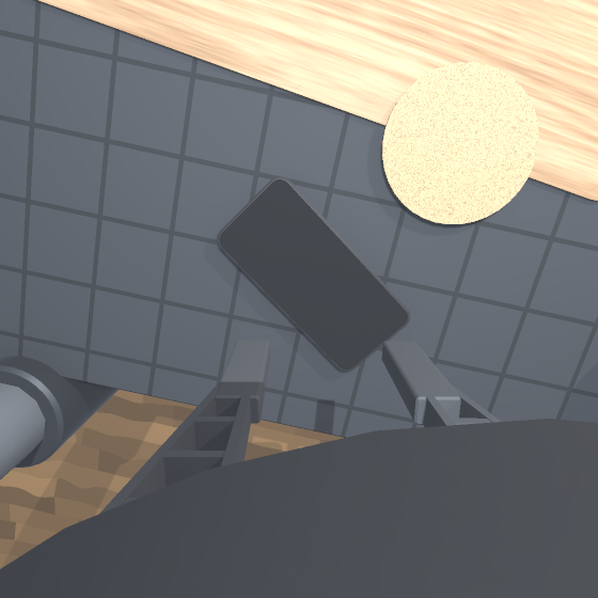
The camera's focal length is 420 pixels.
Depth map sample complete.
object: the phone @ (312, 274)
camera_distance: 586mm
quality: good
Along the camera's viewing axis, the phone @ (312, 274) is 586mm out.
